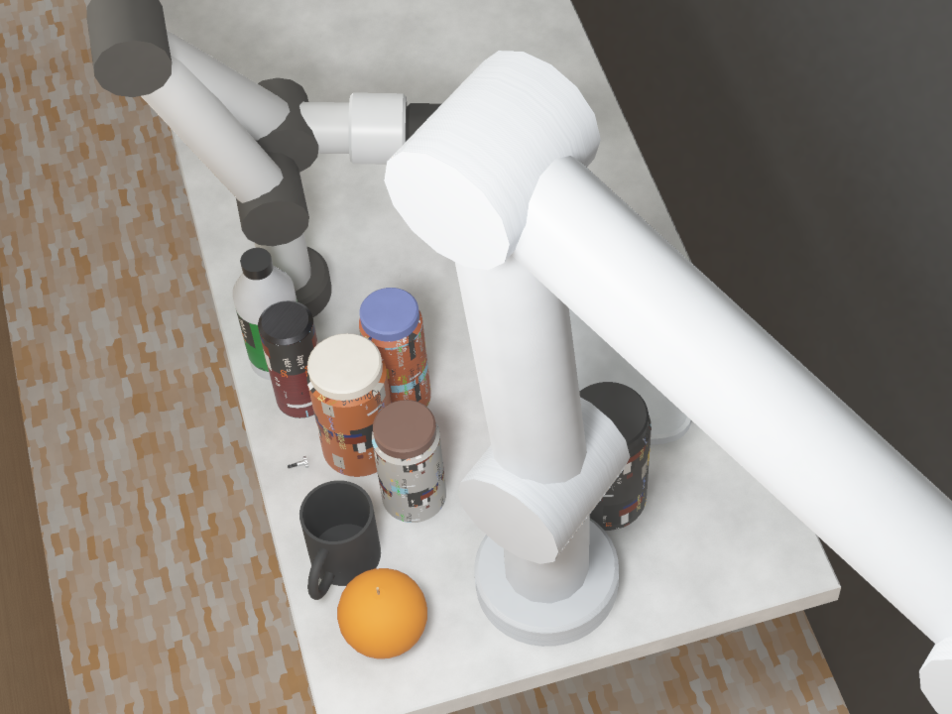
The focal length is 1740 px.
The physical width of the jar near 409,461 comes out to 0.06 m.
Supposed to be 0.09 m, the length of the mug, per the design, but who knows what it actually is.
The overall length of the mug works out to 0.1 m.
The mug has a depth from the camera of 1.67 m.
